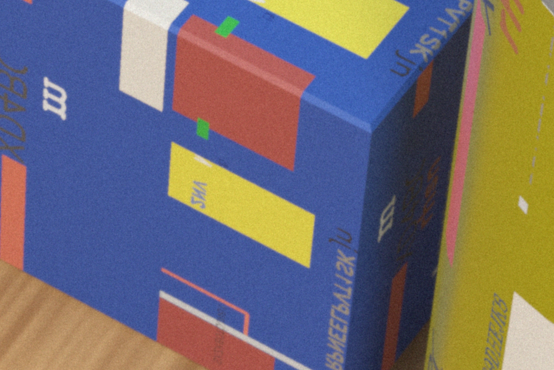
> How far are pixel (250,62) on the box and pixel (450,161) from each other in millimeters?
50 millimeters
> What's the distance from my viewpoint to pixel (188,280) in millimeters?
753 millimeters
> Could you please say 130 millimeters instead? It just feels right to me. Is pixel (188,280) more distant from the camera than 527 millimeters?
Yes
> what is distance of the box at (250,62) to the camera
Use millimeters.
709 millimeters
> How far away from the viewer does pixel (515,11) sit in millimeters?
627 millimeters
